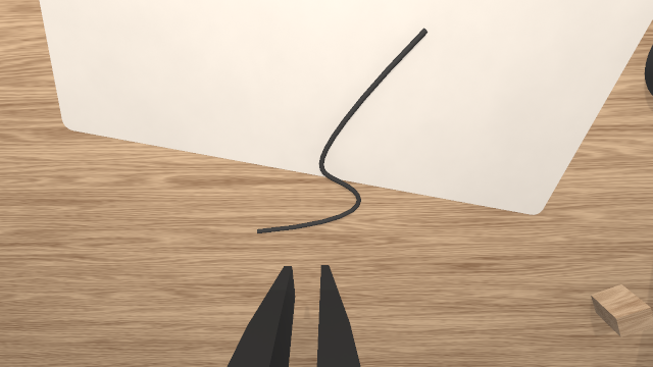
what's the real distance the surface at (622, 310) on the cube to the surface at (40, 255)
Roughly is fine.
Close to 69 cm.
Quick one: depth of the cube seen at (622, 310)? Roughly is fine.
Around 33 cm.
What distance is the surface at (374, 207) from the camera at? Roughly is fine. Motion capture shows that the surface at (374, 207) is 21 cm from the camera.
Depth: 21 cm.
